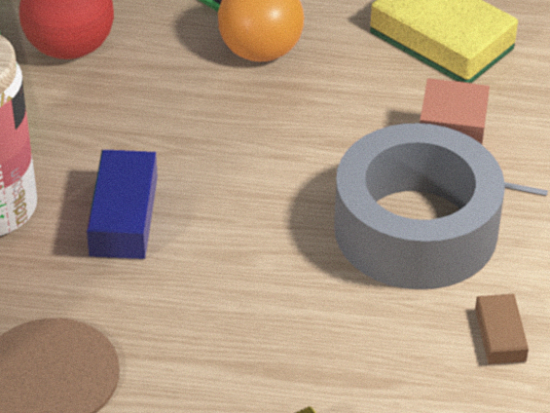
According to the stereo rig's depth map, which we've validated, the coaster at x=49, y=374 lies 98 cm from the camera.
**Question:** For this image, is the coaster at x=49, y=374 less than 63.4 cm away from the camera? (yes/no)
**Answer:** no

